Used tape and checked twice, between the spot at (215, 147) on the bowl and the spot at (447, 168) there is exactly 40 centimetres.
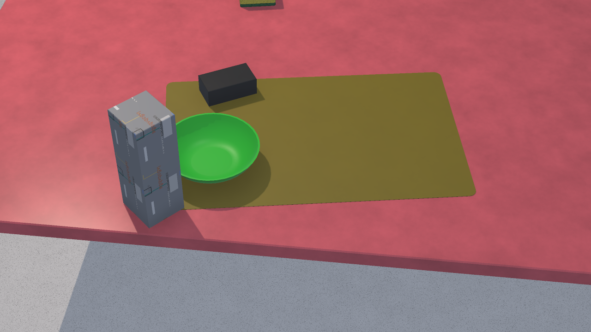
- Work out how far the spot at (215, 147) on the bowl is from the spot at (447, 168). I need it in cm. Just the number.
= 40
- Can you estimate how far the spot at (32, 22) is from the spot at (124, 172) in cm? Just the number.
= 58
